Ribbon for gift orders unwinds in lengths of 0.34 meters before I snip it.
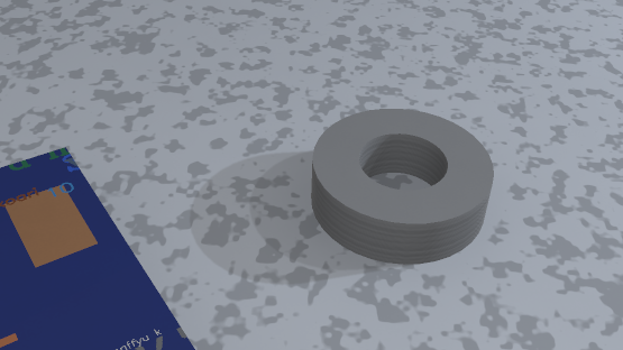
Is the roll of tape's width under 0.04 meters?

No

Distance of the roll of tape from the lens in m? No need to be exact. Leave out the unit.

0.24

